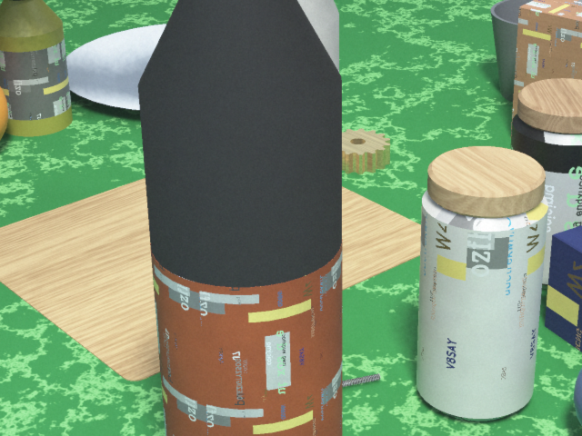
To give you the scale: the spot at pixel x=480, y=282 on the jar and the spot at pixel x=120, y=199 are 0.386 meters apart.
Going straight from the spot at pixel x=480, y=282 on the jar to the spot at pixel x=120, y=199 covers 0.386 meters.
